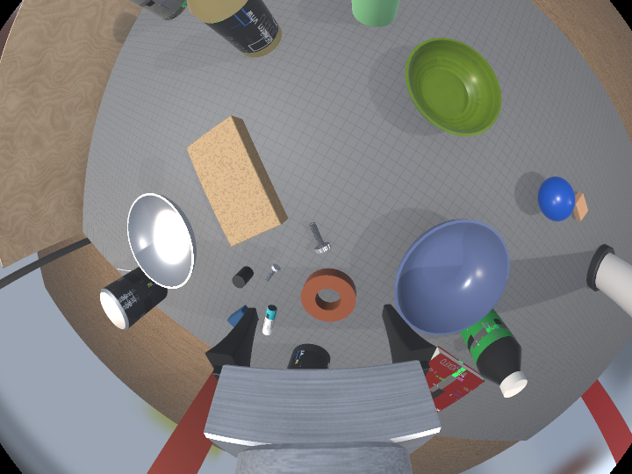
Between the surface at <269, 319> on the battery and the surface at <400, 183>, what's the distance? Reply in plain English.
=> Approximately 24.6 centimetres.
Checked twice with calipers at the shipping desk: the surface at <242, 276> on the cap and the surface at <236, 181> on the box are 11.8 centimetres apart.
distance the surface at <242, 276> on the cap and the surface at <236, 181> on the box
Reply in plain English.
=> No need to estimate: it's 11.8 centimetres.
